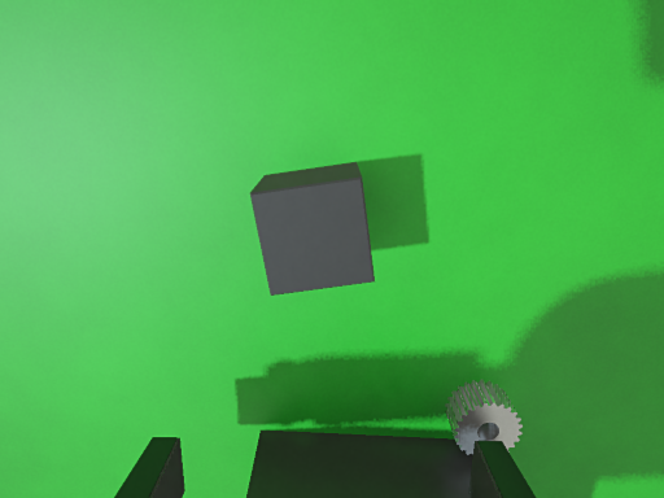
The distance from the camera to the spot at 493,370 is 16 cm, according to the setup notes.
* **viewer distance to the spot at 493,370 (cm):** 16
